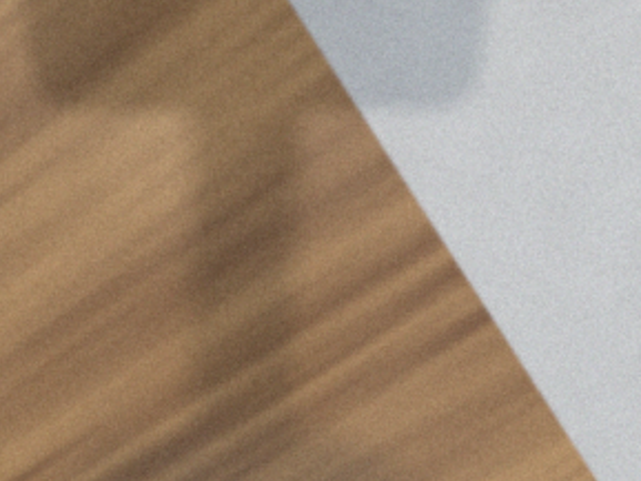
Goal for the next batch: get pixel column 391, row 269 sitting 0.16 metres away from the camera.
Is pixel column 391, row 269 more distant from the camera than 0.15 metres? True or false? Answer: False.
